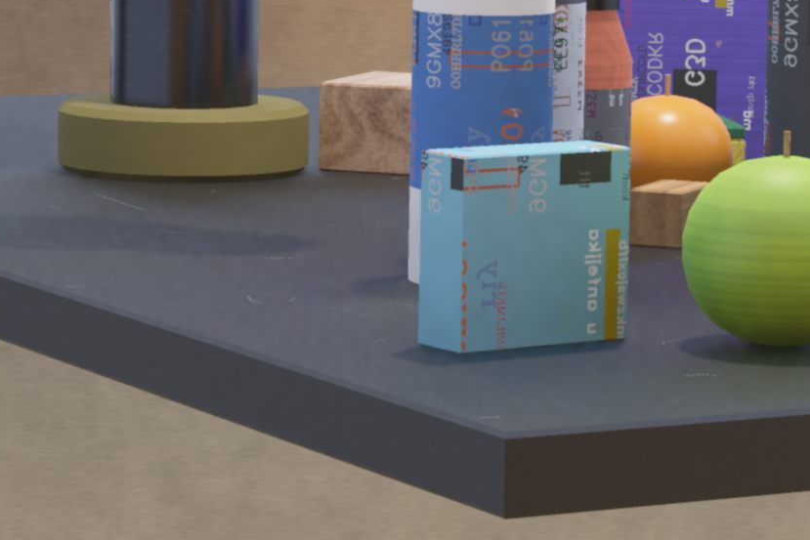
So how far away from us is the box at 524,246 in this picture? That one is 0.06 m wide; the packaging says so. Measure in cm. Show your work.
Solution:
Physical span ≈ 6.0 cm (from the question)
Opposite edges: (420, 245), (627, 249)
Span in pixels = sqrt((627 - 420)^2 + (249 - 245)^2) = 207 px
Focal length ≈ 4220 px
Distance from the camera = focal length * physical span / span in pixels = 4220 * 6.0 / 207 = 122.3 cm
